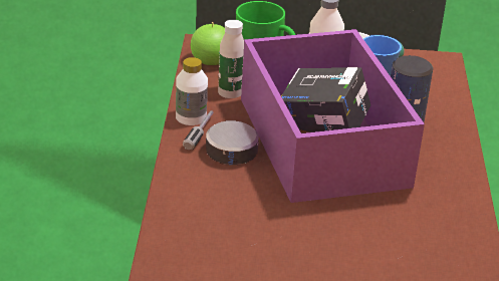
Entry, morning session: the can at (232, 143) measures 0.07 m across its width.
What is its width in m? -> 0.07 m
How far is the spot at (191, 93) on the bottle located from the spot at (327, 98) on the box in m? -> 0.21 m
